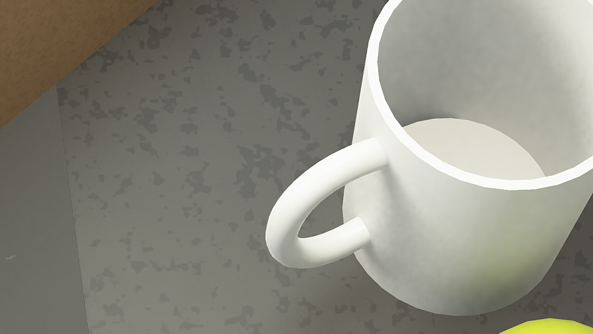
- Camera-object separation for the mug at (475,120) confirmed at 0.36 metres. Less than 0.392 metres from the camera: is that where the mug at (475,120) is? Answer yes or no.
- Yes
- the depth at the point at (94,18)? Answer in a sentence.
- The scene depth at the point at (94,18) is 0.357 metres.
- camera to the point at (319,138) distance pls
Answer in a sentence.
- The range from the camera to the point at (319,138) is 0.36 metres.
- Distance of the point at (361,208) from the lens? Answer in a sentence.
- The point at (361,208) has a depth from the camera of 0.32 metres.
